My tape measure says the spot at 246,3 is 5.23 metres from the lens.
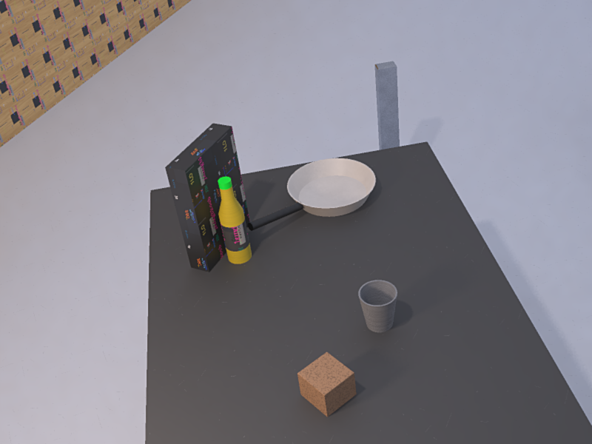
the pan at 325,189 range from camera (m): 2.06
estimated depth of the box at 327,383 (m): 1.43
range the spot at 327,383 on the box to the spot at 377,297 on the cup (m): 0.28
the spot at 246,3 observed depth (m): 5.23
